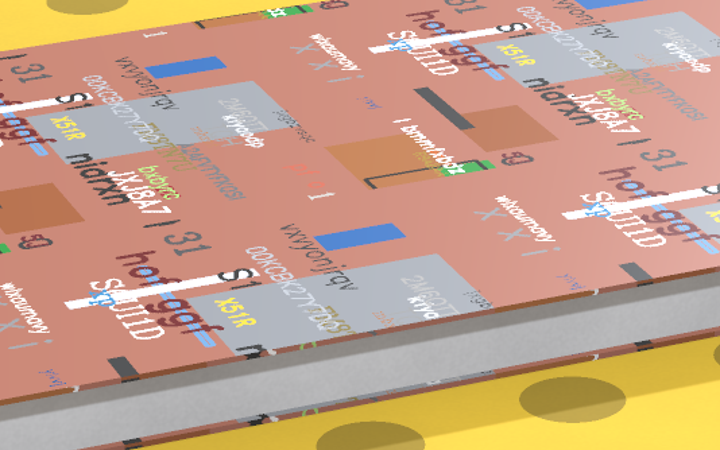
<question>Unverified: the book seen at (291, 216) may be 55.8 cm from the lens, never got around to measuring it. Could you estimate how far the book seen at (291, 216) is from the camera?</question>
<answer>In camera coordinates, the book seen at (291, 216) has a depth of 66.2 cm.</answer>
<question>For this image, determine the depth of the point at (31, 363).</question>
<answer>The point at (31, 363) sits 61 cm from the camera.</answer>
